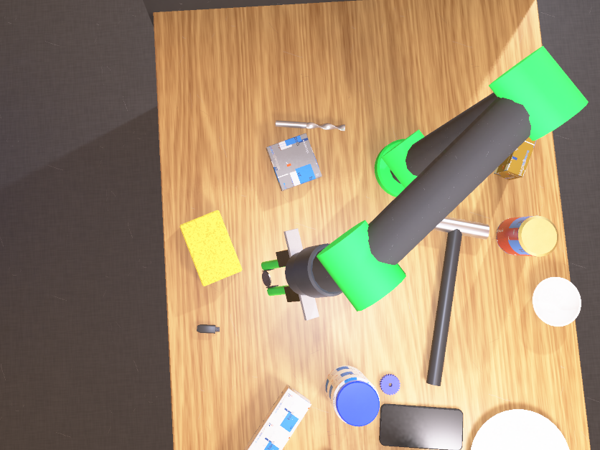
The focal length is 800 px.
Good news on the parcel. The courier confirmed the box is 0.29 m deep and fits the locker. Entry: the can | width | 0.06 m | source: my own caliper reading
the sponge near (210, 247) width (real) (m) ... 0.07
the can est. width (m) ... 0.06
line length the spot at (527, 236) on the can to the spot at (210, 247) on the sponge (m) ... 0.5
